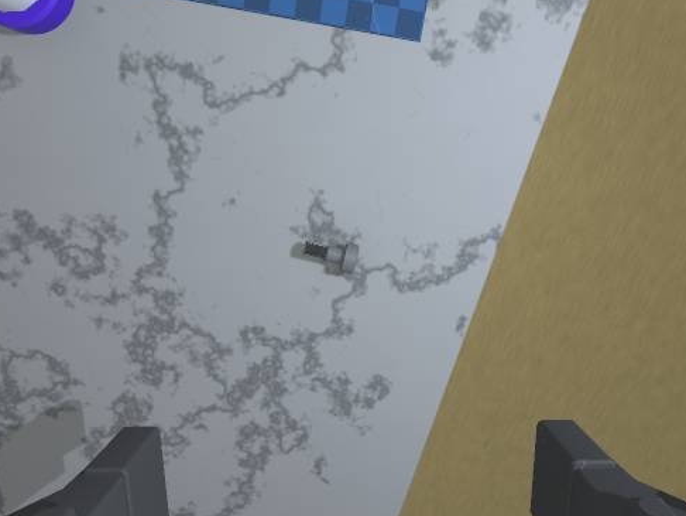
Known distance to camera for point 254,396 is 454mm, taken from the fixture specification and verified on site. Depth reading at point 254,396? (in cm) 45.4
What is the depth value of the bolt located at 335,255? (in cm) 39.3
